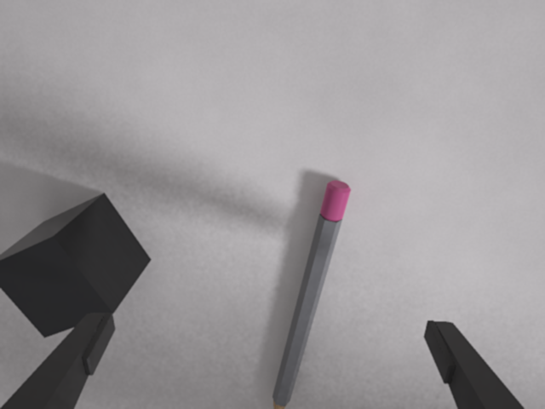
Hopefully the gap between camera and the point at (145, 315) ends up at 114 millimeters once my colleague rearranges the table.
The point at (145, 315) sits 185 millimeters from the camera.
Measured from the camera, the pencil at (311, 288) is 157 millimeters away.
